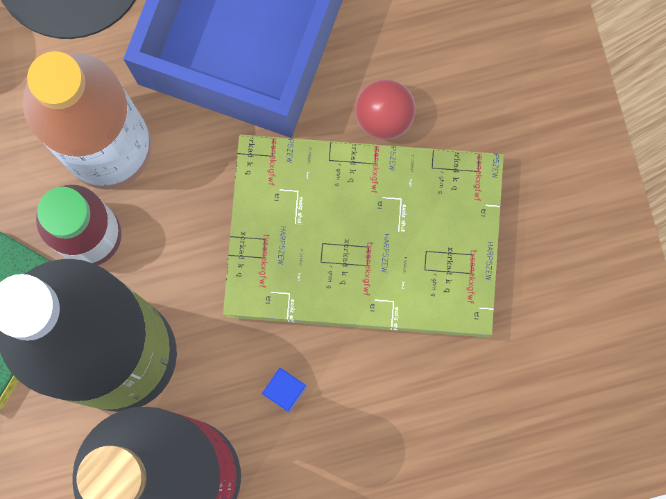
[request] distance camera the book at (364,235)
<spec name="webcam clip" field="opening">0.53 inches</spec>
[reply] 40.5 inches
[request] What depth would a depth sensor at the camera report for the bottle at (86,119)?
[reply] 35.9 inches
